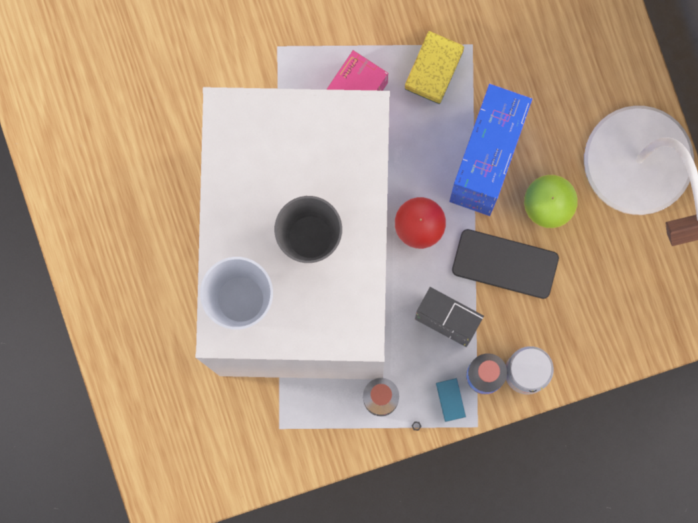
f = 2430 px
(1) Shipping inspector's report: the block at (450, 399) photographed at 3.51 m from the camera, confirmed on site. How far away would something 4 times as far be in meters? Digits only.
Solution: 14.04
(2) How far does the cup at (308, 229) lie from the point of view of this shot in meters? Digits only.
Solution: 3.07
